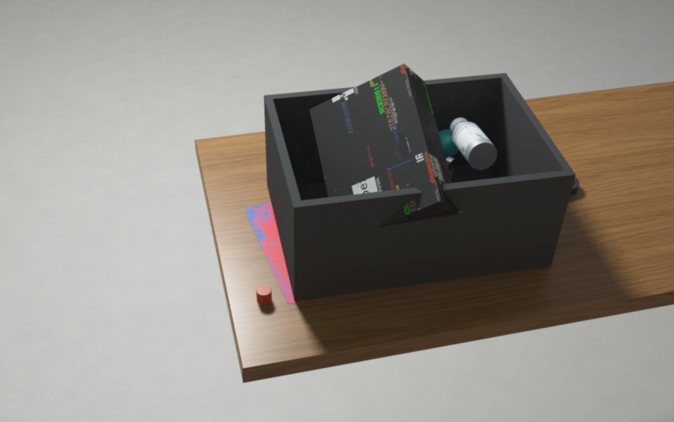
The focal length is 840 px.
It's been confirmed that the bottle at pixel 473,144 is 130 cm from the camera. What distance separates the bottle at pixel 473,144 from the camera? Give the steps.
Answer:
Distance from the camera = 130.0 cm (your figure)
So the depth is 130.0 cm.
